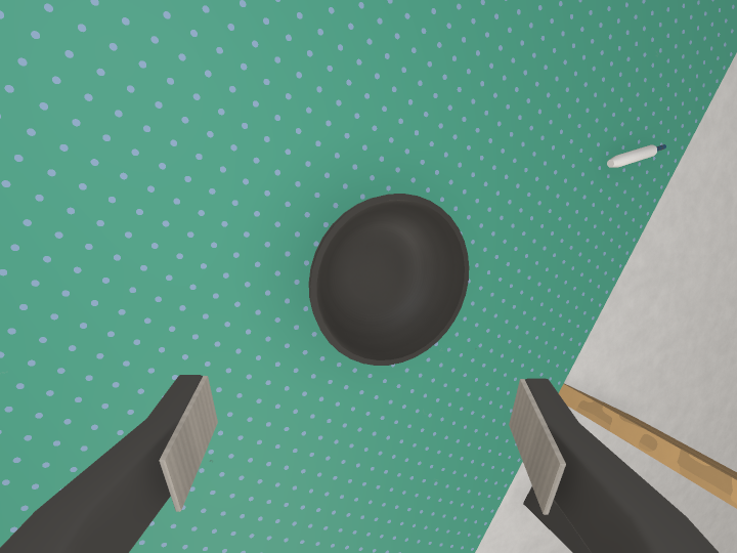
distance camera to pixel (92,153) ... 17.1 cm
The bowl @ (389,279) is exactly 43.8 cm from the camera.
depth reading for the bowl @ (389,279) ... 43.8 cm
